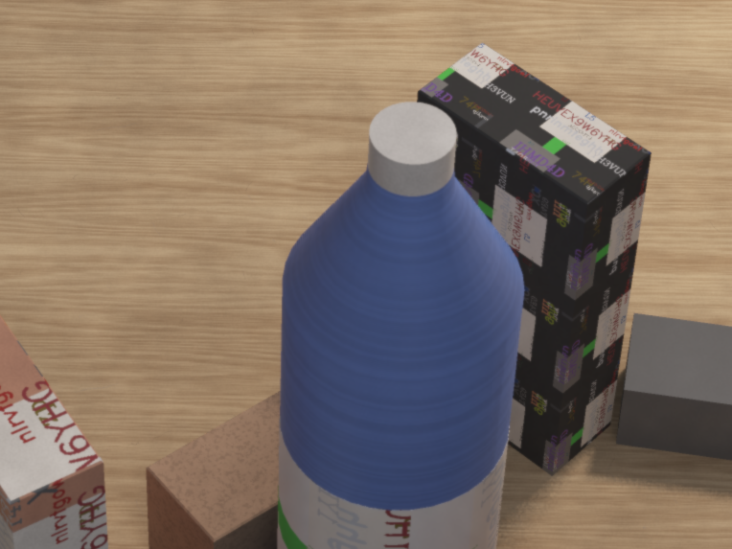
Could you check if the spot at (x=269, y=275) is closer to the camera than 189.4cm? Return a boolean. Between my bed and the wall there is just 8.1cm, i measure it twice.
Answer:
True.
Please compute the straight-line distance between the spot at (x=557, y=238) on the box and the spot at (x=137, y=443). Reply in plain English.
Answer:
From the spot at (x=557, y=238) on the box to the spot at (x=137, y=443) it is 22.9cm.
